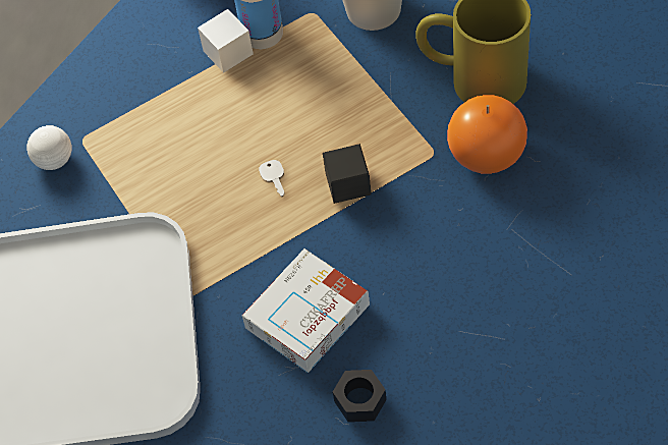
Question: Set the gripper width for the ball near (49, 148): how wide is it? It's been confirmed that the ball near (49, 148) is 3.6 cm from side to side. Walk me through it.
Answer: True size = 3.6 cm (your figure)
Answer: 3.6 cm
